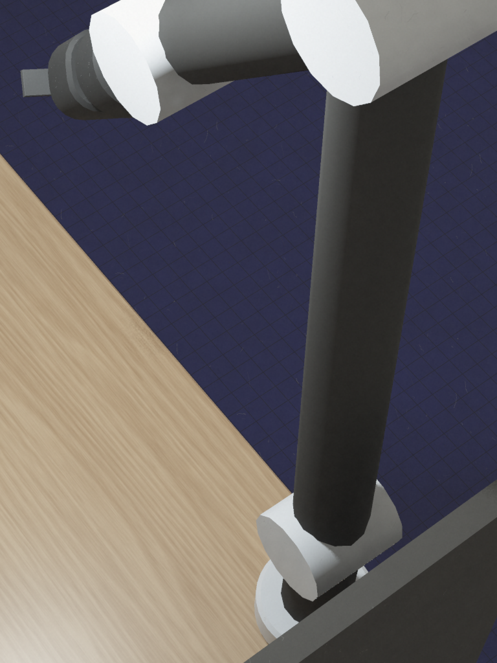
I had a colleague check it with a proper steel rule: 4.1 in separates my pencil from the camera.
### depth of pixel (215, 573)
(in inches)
56.3 in

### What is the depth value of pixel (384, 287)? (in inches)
37.8 in

